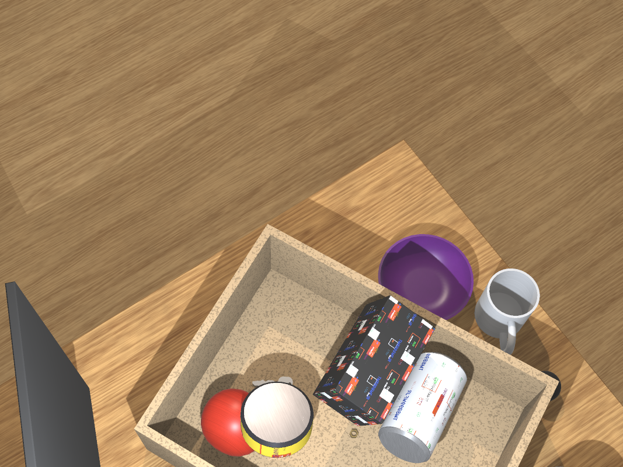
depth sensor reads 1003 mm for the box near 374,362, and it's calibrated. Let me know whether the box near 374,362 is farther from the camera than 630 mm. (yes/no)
Yes.

